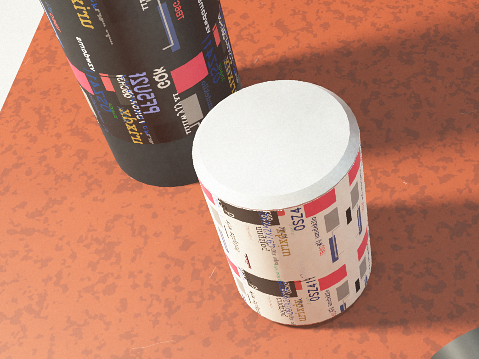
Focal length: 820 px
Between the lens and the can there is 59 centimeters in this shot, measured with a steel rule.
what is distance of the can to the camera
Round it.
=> 59 centimeters
